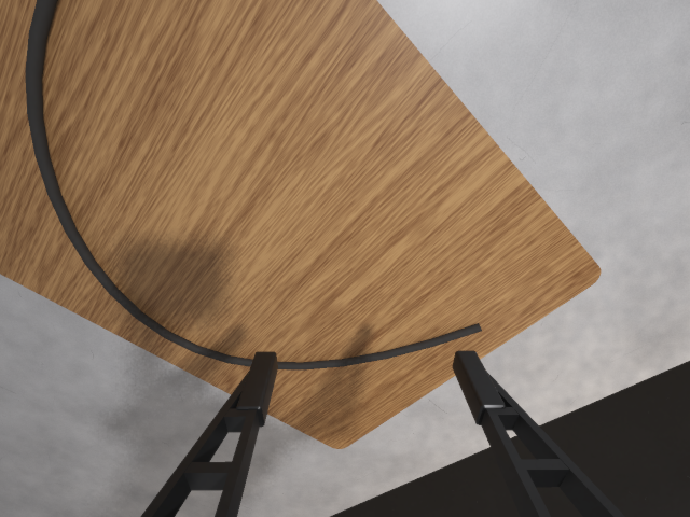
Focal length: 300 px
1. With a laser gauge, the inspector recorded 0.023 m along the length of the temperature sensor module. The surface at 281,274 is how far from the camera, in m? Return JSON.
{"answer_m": 0.207}
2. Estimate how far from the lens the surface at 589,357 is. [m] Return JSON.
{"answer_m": 0.244}
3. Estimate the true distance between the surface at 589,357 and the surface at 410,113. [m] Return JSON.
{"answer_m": 0.239}
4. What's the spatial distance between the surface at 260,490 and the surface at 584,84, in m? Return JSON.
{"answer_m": 0.45}
